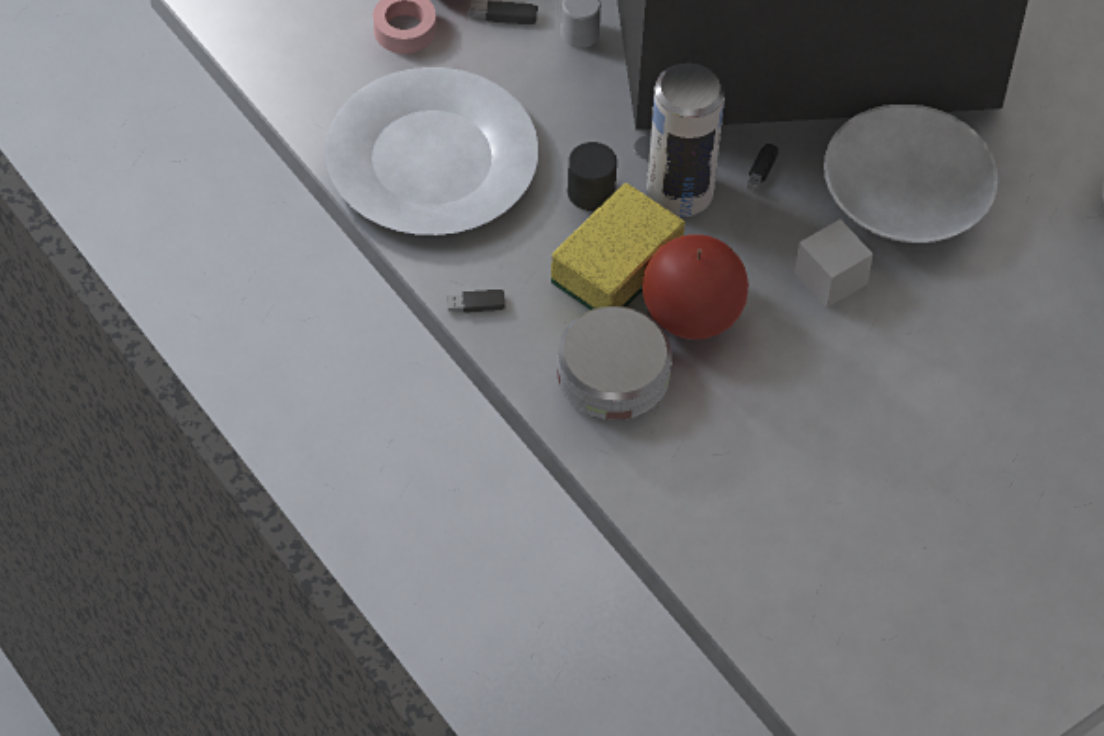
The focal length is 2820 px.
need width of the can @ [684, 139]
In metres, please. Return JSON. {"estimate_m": 0.05}
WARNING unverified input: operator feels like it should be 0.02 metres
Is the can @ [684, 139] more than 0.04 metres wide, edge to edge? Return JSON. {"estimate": true}
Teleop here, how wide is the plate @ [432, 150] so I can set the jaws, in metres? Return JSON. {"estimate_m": 0.17}
